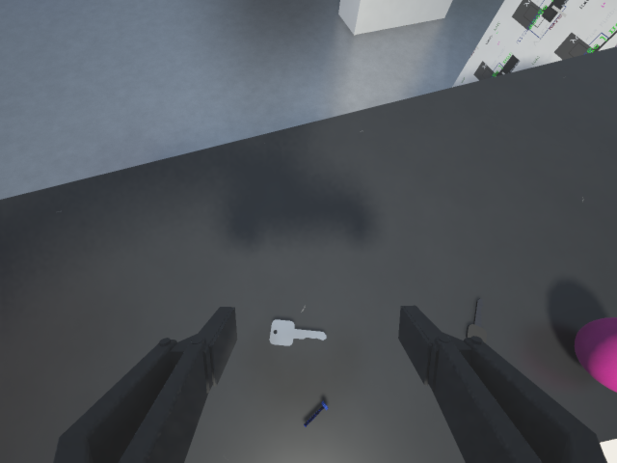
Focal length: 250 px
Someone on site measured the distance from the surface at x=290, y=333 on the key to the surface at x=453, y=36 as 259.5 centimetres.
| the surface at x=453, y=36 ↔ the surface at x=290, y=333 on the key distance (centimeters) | 259.5 |
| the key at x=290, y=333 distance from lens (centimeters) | 27.9 |
